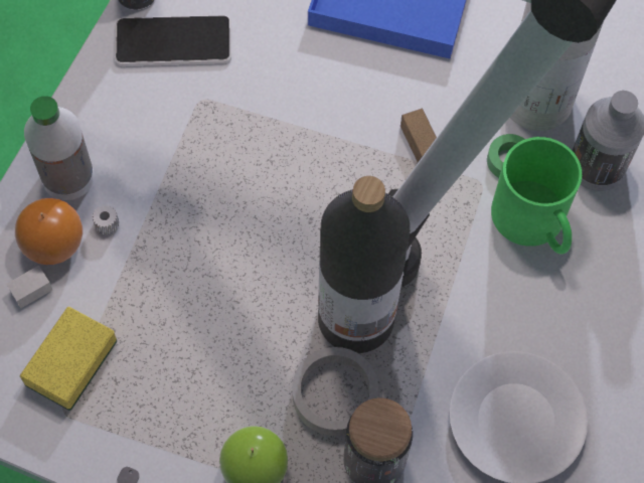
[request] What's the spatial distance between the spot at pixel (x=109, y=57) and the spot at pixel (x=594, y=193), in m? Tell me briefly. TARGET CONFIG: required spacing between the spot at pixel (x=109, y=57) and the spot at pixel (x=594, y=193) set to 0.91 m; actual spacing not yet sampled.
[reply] About 0.62 m apart.
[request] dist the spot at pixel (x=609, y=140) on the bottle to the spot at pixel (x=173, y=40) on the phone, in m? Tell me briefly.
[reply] 0.56 m or so.
